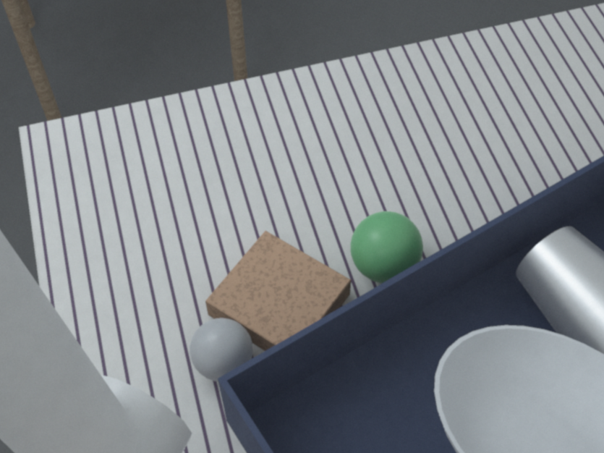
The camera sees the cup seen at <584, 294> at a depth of 61 cm.
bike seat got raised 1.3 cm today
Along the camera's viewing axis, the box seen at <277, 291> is 67 cm out.
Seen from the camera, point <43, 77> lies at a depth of 158 cm.
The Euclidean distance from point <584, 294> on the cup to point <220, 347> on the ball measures 26 cm.
